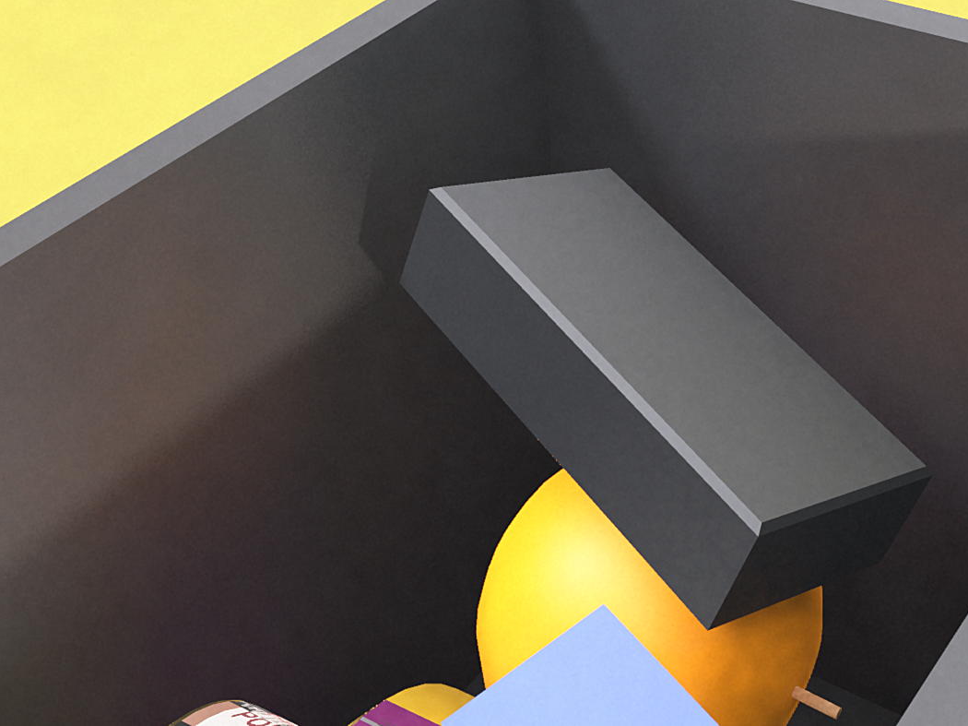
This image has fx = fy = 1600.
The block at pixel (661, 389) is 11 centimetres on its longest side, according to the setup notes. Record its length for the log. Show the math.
Physical span = 11.0 cm (as stated)
No estimate is needed, so the answer is 11.0 cm.
